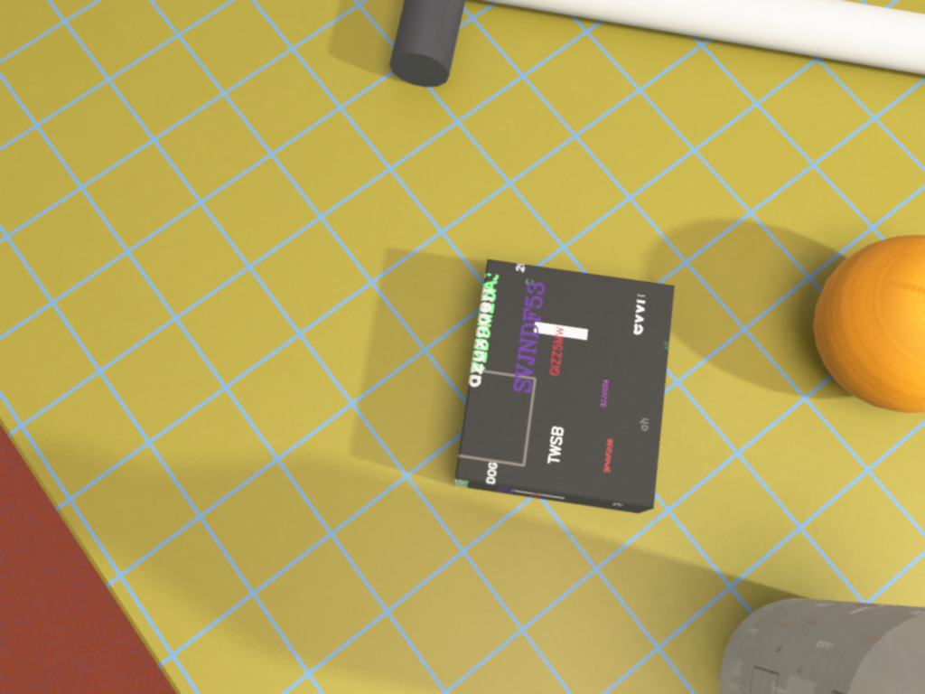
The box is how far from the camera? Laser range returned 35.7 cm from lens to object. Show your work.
Distance ≈ 35.7 cm (your figure)
No estimate is needed, so the answer is 35.7 cm.
